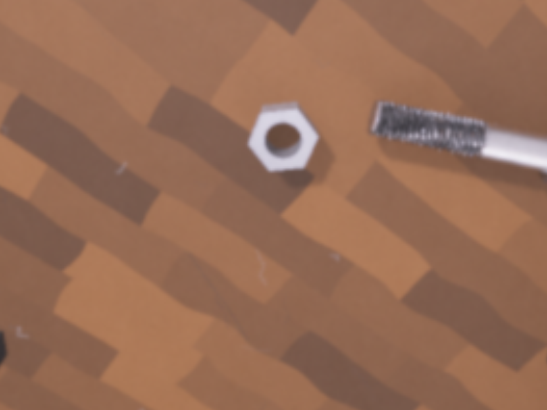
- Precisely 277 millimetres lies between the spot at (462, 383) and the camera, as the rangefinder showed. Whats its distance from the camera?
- 277 millimetres from the camera.
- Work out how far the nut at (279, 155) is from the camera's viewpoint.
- Depth: 228 millimetres.
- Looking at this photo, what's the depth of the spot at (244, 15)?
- The camera is 215 millimetres from the spot at (244, 15).
